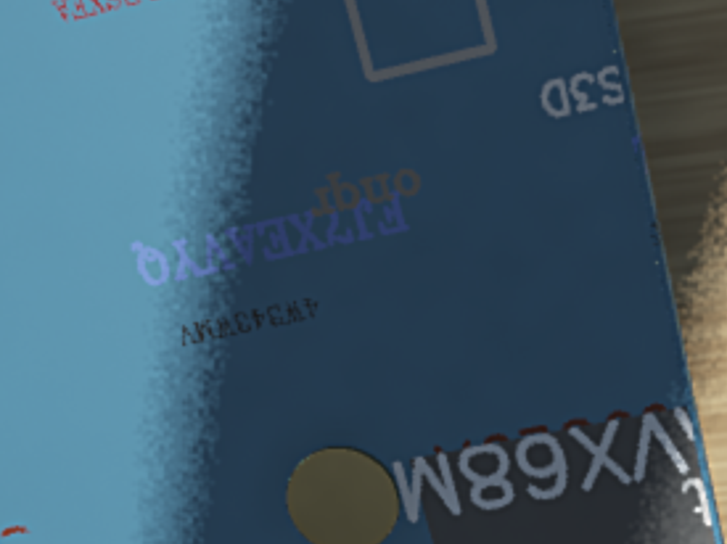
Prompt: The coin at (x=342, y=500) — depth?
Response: 0.183 meters

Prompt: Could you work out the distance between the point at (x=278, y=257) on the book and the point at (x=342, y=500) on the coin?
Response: 0.044 meters

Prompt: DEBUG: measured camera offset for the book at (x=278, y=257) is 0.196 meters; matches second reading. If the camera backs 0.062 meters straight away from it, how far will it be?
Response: 0.258 meters

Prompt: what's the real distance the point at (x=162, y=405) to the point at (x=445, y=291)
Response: 0.061 meters

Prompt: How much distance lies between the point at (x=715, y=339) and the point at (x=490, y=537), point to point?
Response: 0.061 meters

